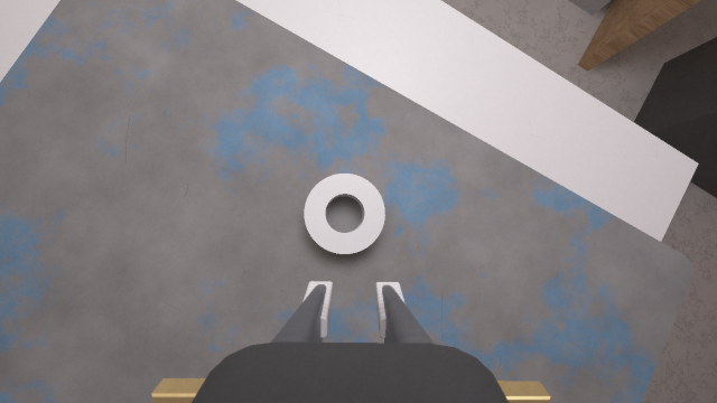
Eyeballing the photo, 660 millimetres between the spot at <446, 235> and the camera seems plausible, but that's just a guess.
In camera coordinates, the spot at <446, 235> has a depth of 289 millimetres.
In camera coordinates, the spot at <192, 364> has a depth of 264 millimetres.
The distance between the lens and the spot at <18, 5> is 280 millimetres.
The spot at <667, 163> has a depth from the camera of 315 millimetres.
